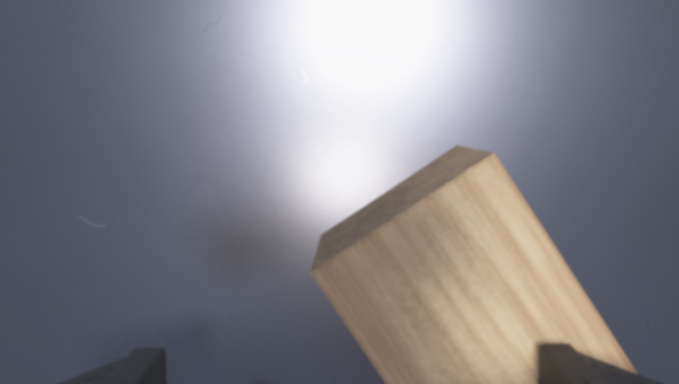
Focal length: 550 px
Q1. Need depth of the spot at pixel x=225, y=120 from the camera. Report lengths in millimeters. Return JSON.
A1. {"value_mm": 148}

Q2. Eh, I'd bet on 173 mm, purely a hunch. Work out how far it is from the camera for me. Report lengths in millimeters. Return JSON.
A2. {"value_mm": 148}

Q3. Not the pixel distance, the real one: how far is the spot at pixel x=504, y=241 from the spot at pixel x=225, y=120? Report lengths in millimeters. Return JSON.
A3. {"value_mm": 80}

